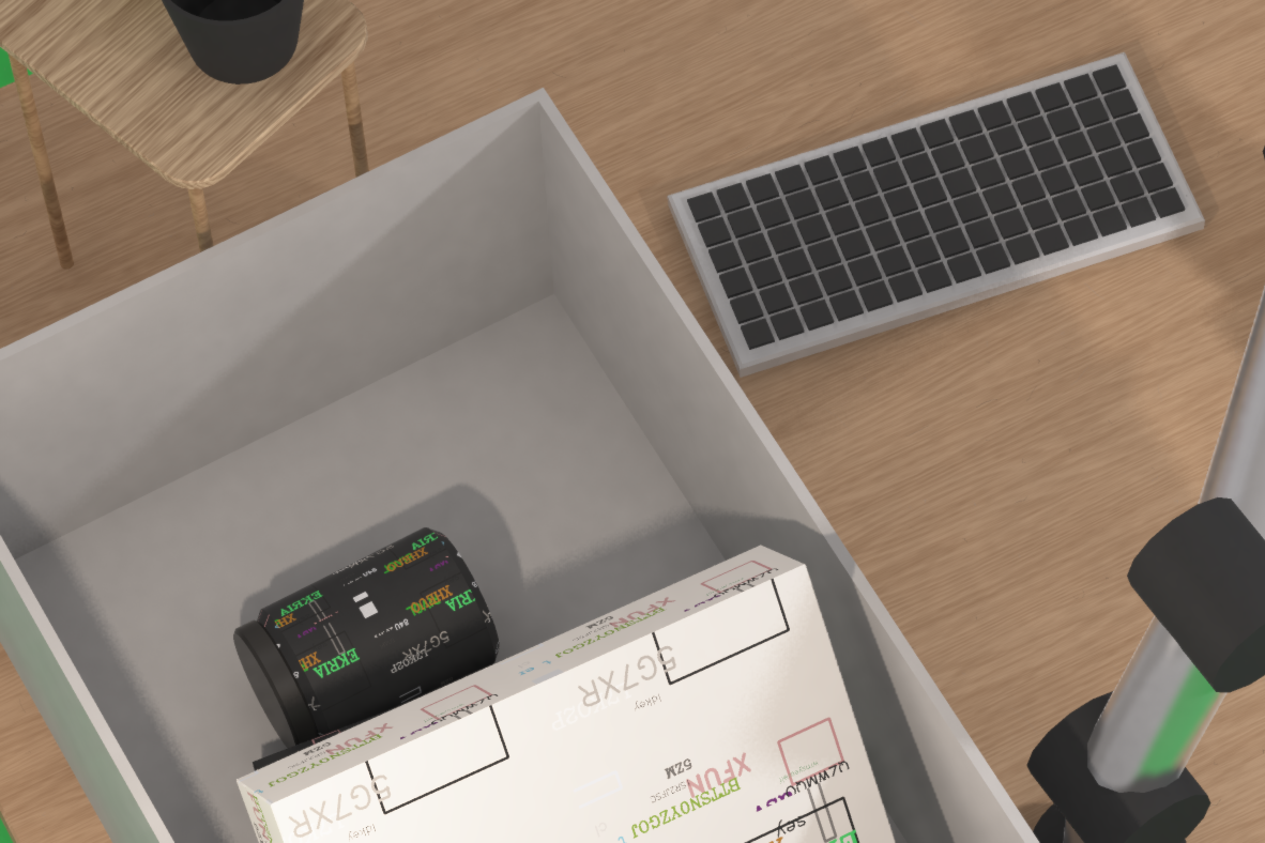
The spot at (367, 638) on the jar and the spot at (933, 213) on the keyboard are 0.5 metres apart.
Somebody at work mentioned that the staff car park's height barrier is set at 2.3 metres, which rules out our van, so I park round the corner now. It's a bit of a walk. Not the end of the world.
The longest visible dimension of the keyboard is 0.3 metres.
